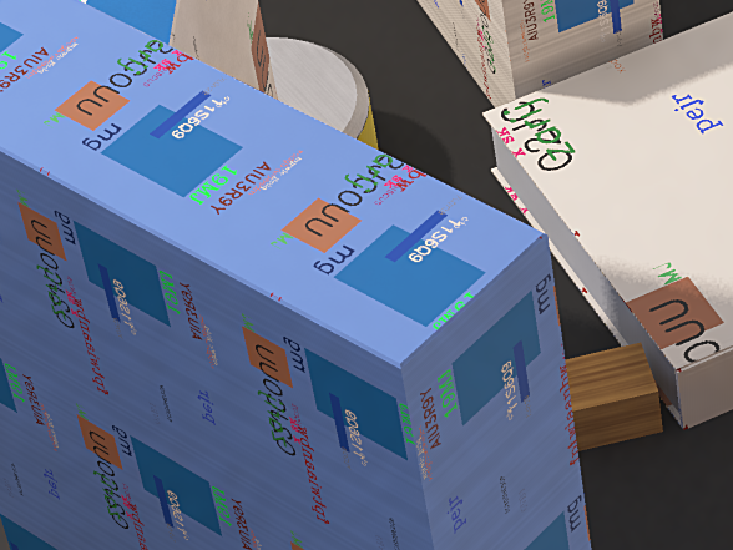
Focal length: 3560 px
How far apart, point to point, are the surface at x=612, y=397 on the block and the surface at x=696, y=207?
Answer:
9cm
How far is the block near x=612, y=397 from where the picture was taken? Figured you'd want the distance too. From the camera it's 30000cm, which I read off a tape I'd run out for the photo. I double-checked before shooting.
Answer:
30000cm can't be right. It looks like about 121cm.
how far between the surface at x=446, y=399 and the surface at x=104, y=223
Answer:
11cm
